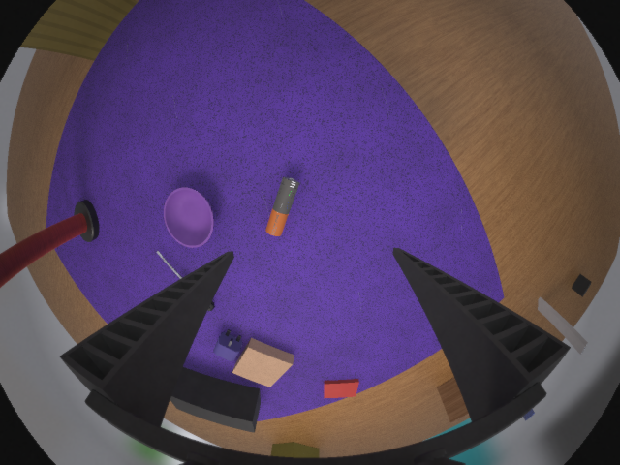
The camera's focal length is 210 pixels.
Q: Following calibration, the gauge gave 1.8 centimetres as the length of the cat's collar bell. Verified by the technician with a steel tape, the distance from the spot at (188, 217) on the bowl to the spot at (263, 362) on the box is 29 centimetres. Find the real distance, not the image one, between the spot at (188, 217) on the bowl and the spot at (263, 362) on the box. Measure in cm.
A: 29 centimetres
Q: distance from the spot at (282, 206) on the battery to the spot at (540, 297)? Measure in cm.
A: 239.4 centimetres
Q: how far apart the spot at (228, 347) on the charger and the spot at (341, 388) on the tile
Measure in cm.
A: 27.5 centimetres
